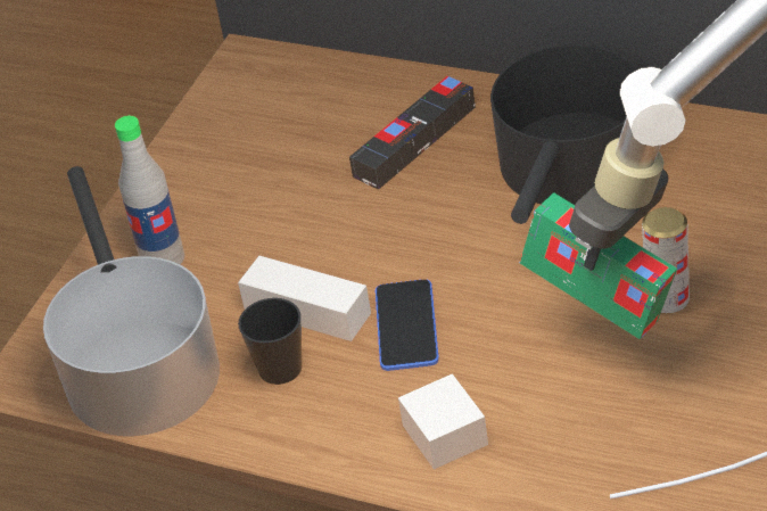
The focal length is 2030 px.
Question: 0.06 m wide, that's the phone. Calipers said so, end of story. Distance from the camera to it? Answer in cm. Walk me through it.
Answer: True span ≈ 6.0 cm (from the question)
Opposite edges: (377, 327), (435, 322)
Apparent span = √((435 − 377)² + (327 − 322)²) = 58 px
Distance = focal length × true span / apparent span = 2030 × 6.0 / 58 = 210.0 cm
